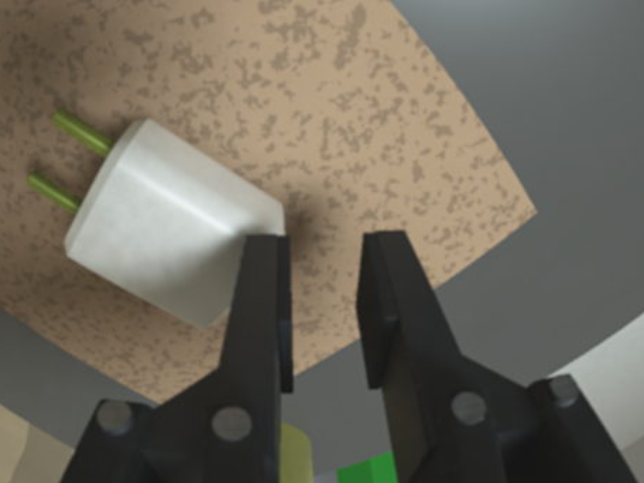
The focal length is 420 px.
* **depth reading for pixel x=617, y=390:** 82 inches.
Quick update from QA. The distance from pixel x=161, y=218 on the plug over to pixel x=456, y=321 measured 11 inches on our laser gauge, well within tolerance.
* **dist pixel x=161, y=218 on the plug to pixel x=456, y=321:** 11 inches.
